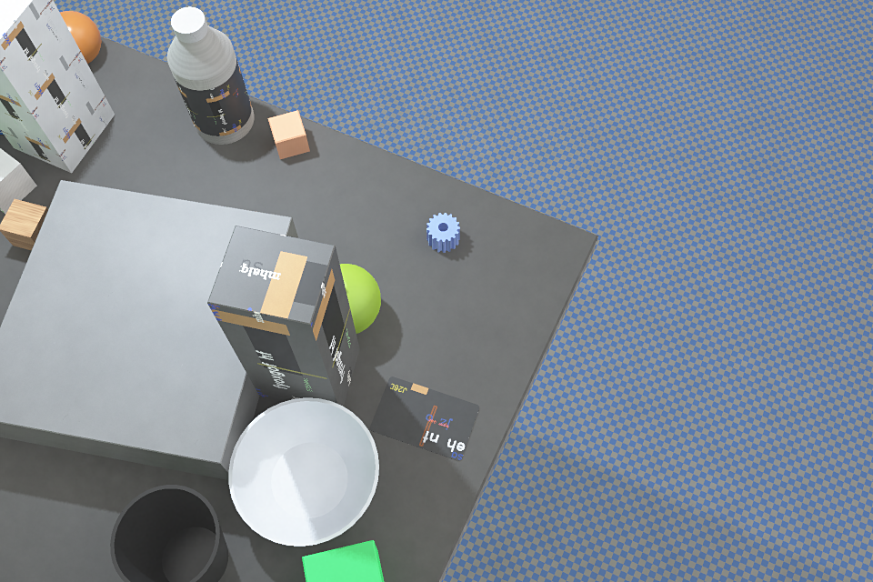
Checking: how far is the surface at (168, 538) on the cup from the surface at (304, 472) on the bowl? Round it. Approx. 12cm
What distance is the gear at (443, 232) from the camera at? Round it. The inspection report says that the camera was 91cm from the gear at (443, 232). 91cm
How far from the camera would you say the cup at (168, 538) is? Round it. Approx. 81cm
